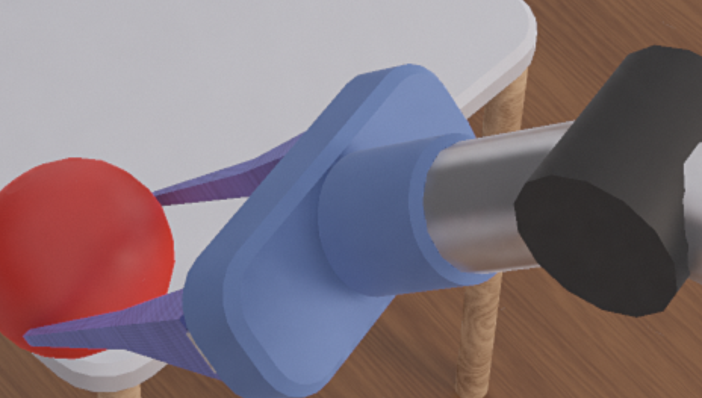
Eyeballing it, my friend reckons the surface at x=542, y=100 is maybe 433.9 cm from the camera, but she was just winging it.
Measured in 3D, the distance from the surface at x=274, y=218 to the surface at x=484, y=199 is 7.6 cm.
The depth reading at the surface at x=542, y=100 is 236.8 cm.
